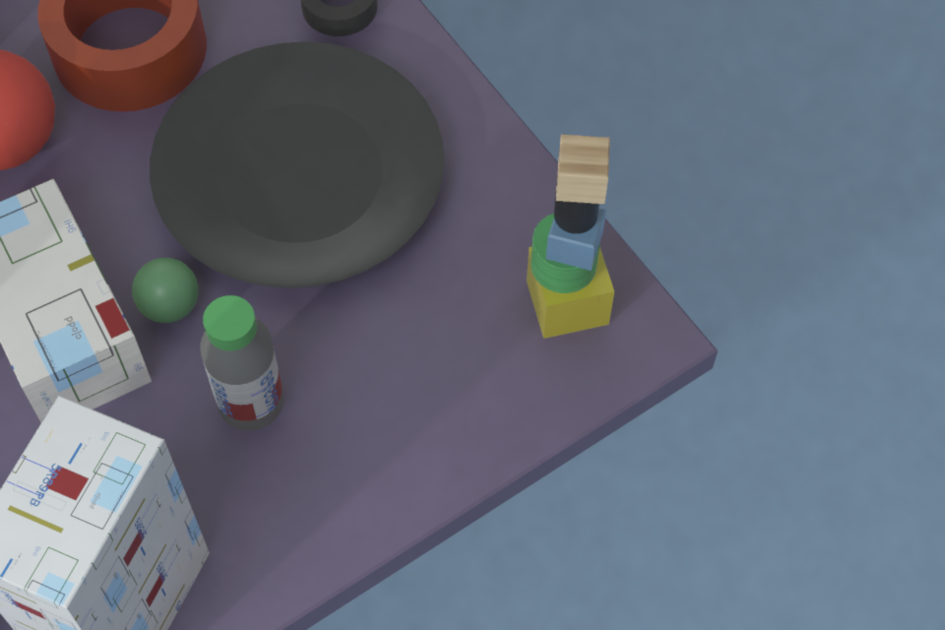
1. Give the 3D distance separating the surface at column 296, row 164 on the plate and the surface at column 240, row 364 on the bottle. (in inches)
8.4
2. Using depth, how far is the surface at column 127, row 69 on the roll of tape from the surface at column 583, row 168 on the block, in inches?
14.3
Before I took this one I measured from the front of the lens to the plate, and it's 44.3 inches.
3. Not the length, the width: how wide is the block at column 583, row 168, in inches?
1.1
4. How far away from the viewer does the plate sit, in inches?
44.3
